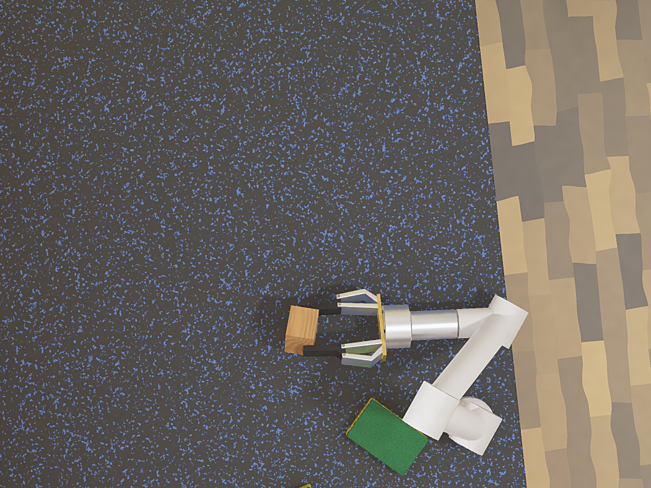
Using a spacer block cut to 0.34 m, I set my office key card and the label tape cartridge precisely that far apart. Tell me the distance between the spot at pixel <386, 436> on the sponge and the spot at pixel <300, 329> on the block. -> ~0.23 m
